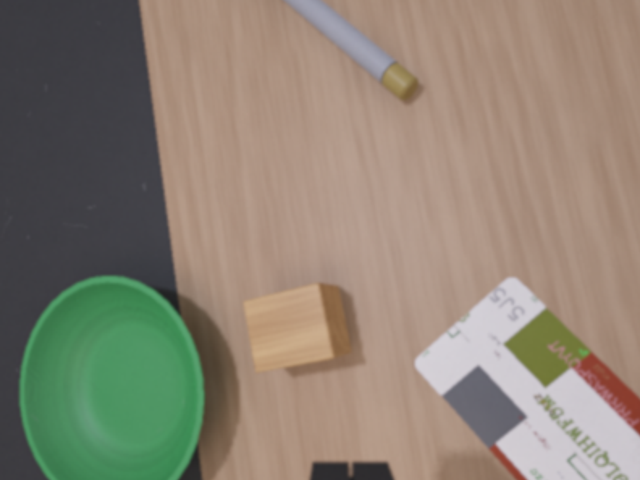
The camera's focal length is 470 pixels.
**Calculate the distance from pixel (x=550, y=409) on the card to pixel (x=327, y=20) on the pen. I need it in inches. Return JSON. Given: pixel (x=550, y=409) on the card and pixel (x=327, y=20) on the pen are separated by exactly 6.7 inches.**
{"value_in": 6.7}

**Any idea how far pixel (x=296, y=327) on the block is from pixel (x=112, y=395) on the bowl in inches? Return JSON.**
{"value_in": 4.4}

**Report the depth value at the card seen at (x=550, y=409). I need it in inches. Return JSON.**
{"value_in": 6.1}

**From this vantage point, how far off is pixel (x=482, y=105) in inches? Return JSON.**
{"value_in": 7.1}

